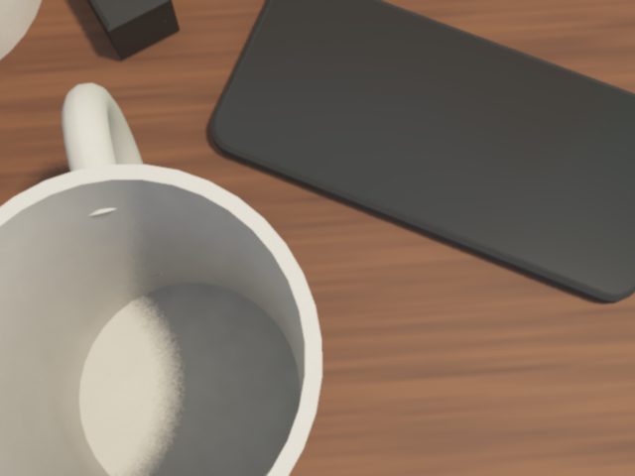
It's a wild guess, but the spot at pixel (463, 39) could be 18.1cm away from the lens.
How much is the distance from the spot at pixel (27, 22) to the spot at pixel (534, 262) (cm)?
Roughly 18.8cm.
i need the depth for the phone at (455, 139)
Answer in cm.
25.7cm or so.
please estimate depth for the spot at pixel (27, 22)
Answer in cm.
That's 26.9cm.
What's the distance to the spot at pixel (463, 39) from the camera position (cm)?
It's roughly 26.6cm from the lens.
